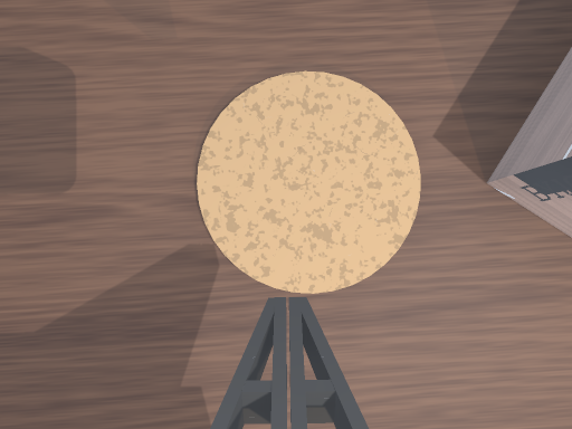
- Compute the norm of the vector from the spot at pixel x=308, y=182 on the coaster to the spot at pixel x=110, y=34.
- Approx. 4.5 inches.
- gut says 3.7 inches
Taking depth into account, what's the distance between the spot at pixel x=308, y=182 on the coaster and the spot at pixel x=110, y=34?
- Approx. 4.5 inches.
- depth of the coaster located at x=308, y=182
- Approx. 8 inches.
